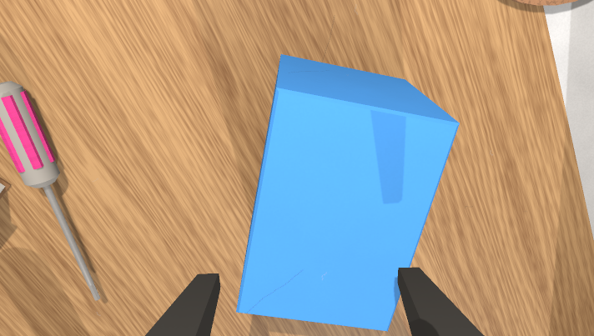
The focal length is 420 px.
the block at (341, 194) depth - 14cm
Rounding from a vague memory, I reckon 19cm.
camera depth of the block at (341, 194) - 14cm
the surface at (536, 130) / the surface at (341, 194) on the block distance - 12.7cm
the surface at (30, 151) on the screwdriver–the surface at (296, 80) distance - 12.9cm
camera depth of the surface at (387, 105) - 13.5cm
